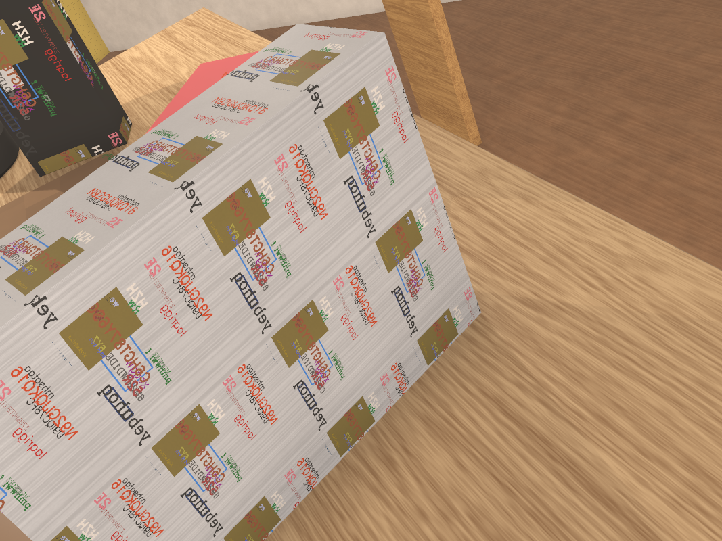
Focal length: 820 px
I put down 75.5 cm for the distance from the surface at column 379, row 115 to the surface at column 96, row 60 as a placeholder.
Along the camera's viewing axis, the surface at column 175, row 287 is 30 cm out.
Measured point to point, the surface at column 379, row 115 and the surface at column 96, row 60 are 379.1 cm apart.
